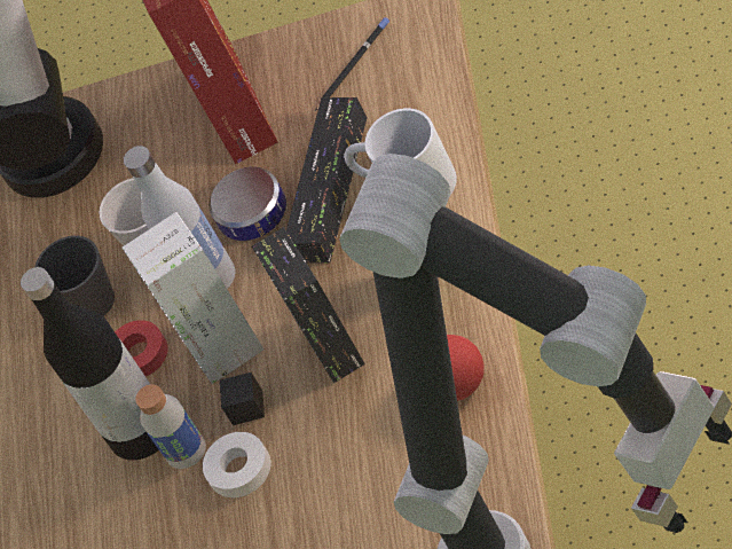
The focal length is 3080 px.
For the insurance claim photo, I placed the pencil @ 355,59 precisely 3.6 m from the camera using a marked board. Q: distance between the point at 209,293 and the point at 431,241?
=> It comes to 0.75 m.
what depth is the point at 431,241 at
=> The depth is 2.59 m.
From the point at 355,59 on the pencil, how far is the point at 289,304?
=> Straight line: 0.47 m.
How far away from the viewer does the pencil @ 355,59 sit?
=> The depth is 3.6 m.
